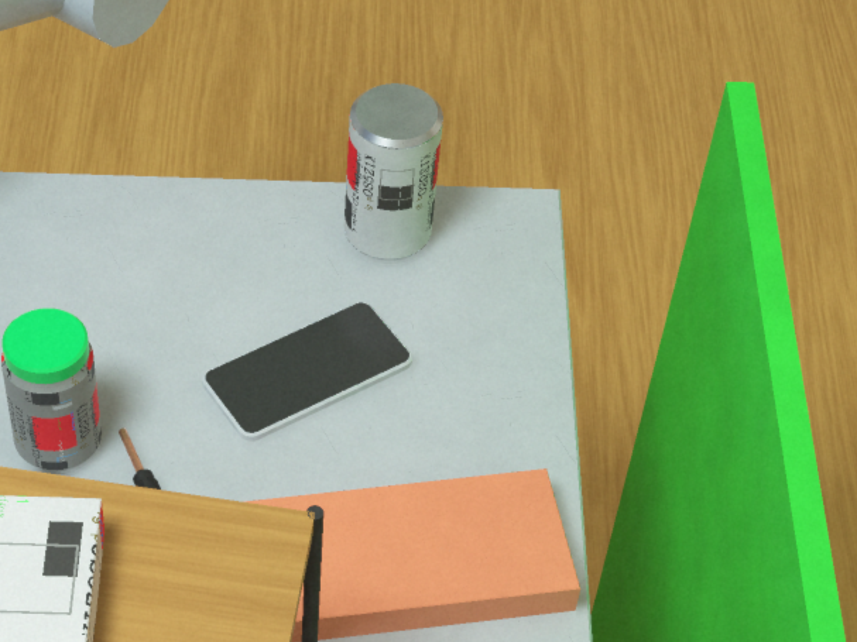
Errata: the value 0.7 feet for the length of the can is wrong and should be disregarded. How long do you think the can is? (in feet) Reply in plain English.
Approximately 0.4 feet.

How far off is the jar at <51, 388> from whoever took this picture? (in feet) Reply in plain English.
The depth is 4.1 feet.

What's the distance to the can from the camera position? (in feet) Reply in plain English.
4.5 feet.

